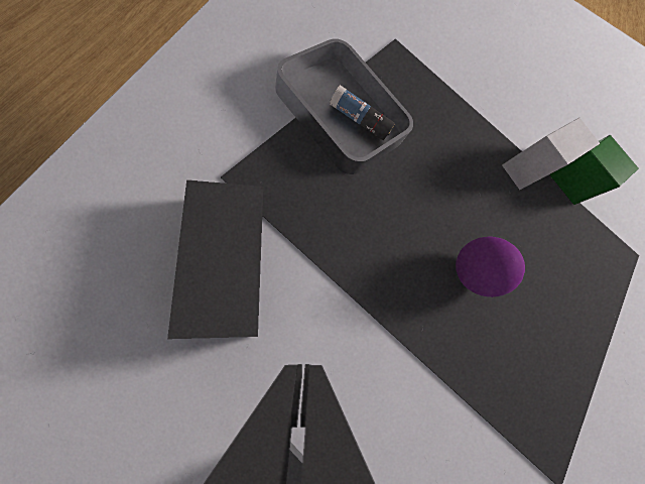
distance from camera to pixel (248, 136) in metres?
0.296

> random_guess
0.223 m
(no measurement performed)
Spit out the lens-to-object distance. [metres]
0.296

